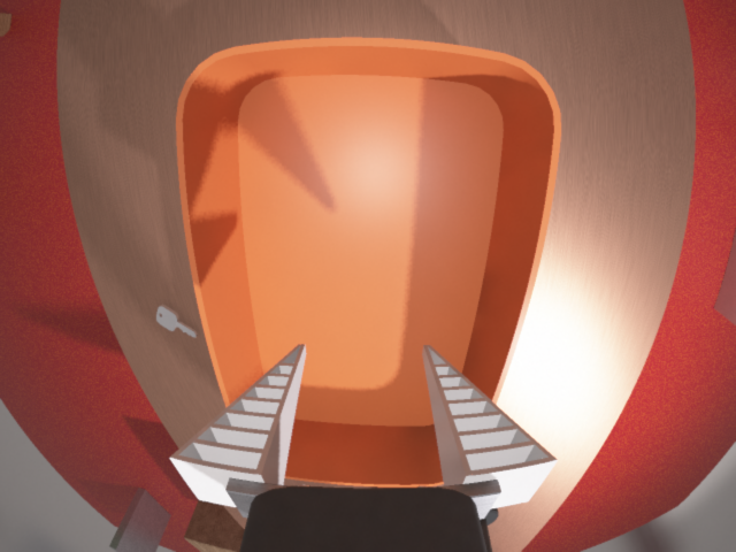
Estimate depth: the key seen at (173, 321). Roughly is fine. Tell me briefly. The z-distance from the camera to the key seen at (173, 321) is 26 centimeters.
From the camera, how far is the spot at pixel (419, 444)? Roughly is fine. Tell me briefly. Along the camera's viewing axis, the spot at pixel (419, 444) is 28 centimeters out.
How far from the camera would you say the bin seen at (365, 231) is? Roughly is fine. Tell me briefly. The z-distance from the camera to the bin seen at (365, 231) is 22 centimeters.
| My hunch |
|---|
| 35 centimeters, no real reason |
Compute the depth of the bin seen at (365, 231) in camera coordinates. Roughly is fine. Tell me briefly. The distance from the camera to the bin seen at (365, 231) is 22 centimeters.
